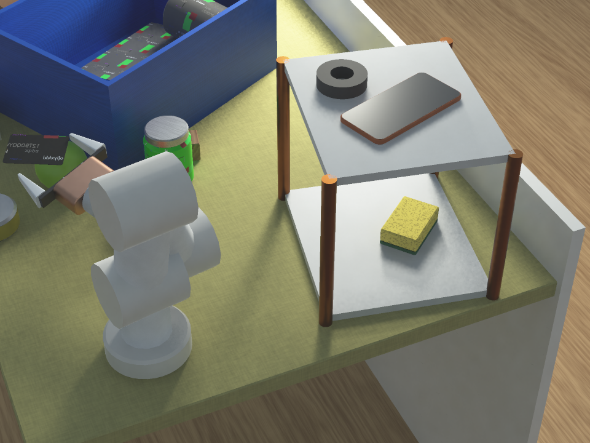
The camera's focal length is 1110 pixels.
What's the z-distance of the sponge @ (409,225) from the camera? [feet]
5.3
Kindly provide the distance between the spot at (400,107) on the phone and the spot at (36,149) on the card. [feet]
1.7
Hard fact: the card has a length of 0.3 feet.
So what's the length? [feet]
0.3
